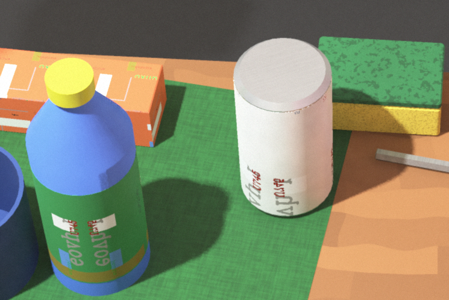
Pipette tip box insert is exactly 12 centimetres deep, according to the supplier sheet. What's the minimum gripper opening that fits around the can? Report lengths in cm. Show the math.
Depth ≈ 120.8 cm
Edges: (237, 128), (332, 126)
Span in pixels = sqrt((332 - 237)^2 + (128 - 126)^2) = 95 px
Focal length ≈ 1770 px
Real span = depth * span in pixels / focal length = 120.8 * 95 / 1770 = 6.5 cm
